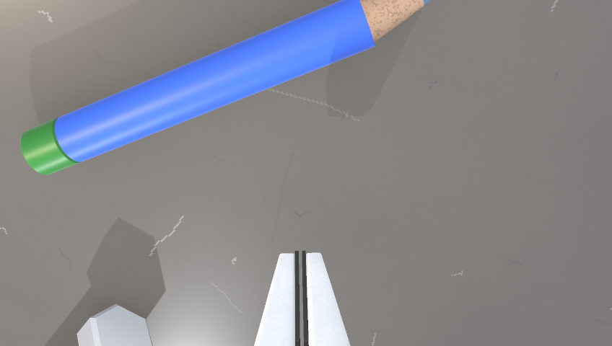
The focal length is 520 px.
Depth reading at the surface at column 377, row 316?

8.8 inches

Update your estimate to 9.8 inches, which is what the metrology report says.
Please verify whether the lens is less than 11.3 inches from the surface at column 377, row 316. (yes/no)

yes

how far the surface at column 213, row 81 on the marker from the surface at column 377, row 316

5.5 inches

